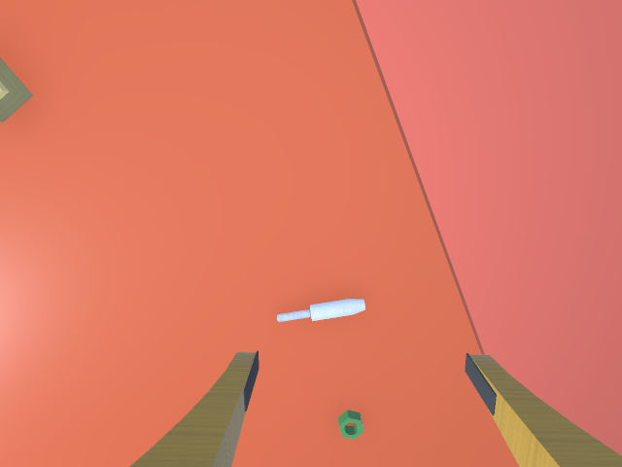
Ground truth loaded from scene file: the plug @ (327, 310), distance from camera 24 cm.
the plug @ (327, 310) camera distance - 24 cm
